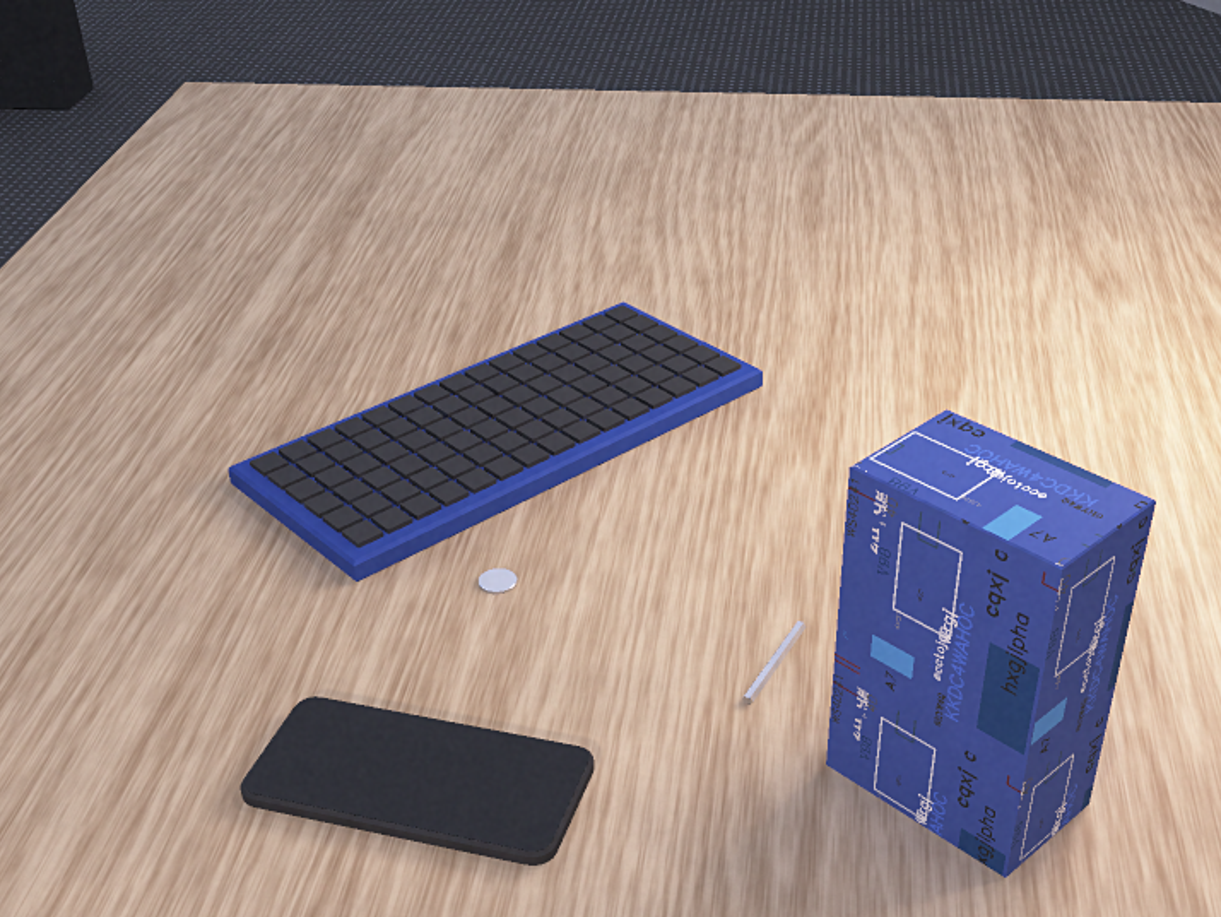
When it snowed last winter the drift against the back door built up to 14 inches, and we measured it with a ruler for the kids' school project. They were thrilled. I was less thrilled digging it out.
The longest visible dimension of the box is 7 inches.
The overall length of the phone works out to 6 inches.
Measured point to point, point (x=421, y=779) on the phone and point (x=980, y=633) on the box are 10 inches apart.
